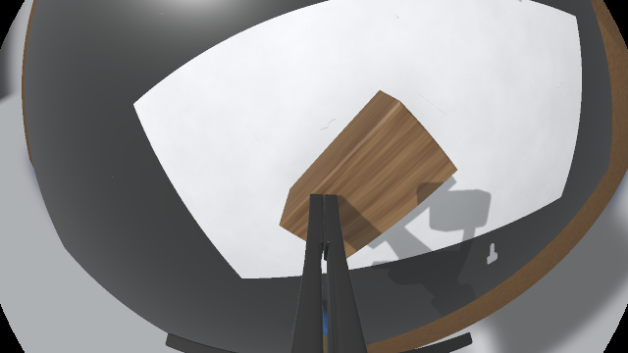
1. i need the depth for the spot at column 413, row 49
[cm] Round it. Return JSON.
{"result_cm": 12}
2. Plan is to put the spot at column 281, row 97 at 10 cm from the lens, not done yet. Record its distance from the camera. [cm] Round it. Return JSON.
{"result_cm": 15}
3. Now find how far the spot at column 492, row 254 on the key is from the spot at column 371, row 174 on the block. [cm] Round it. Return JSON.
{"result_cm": 28}
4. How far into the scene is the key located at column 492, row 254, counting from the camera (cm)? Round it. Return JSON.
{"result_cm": 22}
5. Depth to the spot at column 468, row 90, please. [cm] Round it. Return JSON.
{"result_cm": 13}
